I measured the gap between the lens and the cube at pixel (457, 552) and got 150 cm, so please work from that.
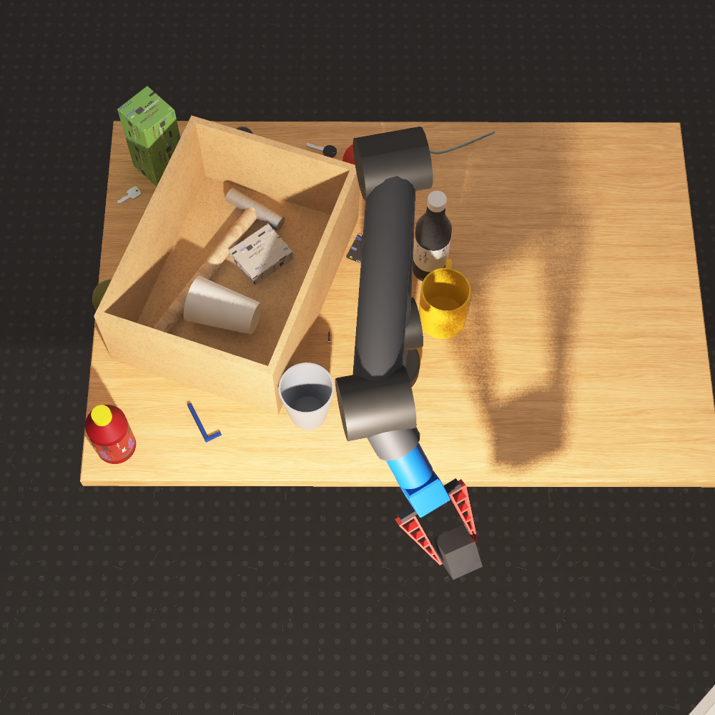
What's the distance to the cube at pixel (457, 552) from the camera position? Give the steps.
Distance from the camera = 150.0 cm, as given
No estimate is needed, so the answer is 150.0 cm.
